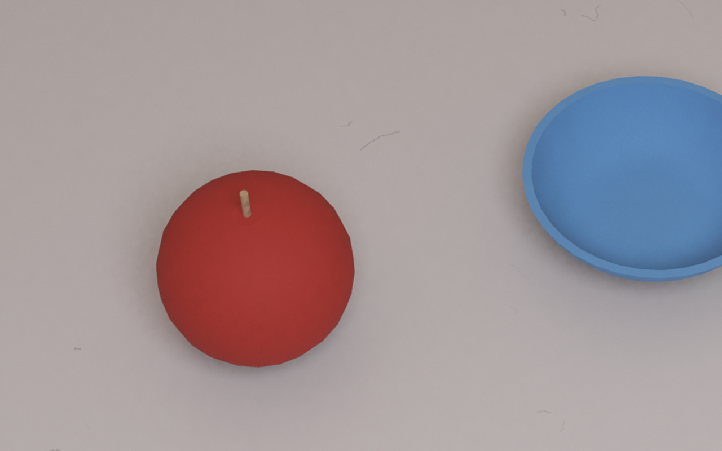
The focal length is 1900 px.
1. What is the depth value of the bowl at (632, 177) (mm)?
Roughly 642 millimeters.
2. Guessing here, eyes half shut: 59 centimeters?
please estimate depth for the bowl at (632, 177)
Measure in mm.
642 millimeters, roughly.
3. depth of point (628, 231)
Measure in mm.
Point (628, 231) sits about 628 millimeters away.
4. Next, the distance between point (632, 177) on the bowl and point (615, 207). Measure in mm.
Looks like 14 millimeters.
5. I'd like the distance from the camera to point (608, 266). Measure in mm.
I'd say 597 millimeters.
